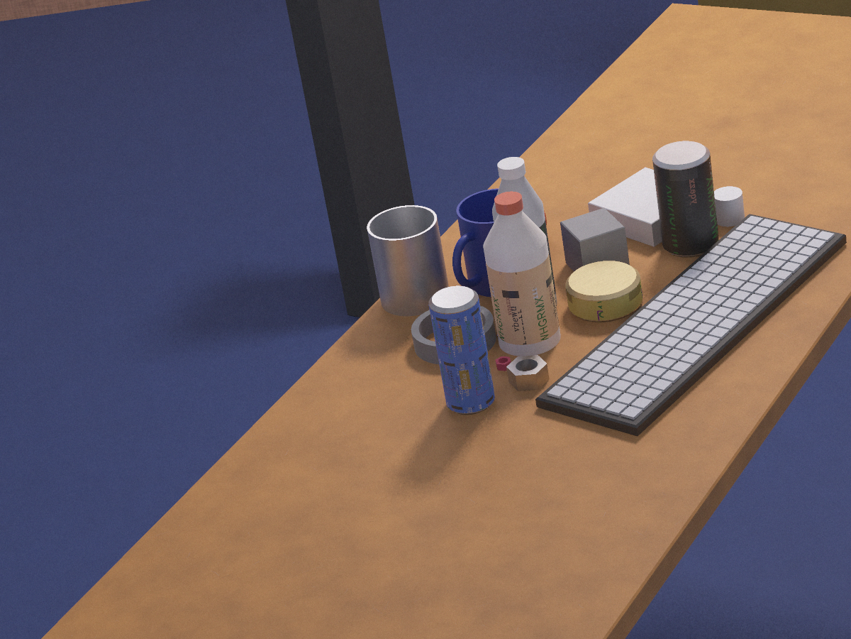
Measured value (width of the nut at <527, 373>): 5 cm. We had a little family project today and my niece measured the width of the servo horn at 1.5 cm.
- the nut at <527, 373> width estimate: 5 cm
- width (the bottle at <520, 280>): 8 cm
